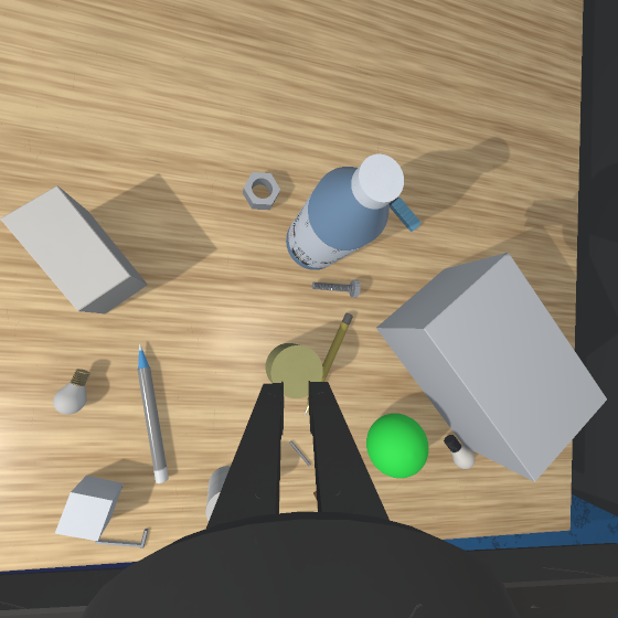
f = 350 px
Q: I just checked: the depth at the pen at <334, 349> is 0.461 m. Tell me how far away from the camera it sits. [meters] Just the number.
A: 0.461
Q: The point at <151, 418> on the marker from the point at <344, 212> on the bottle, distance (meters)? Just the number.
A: 0.315
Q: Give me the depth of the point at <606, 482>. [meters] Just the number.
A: 0.66
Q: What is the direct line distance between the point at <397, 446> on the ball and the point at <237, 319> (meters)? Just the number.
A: 0.247
